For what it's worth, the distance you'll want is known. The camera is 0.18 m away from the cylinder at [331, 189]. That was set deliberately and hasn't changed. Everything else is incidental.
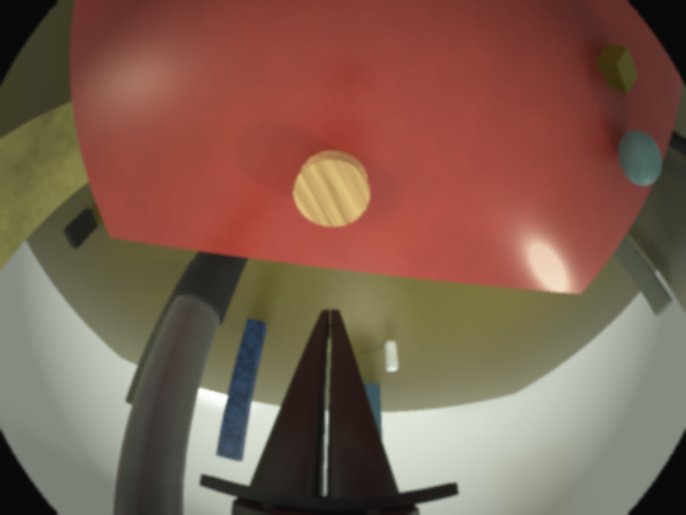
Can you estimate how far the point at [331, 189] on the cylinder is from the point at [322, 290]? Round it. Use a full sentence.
As the crow flies, the point at [331, 189] on the cylinder to the point at [322, 290] is 1.19 m.
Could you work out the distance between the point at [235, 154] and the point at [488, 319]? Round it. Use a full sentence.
The distance from the point at [235, 154] to the point at [488, 319] is 1.96 m.
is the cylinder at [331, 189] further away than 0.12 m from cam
yes
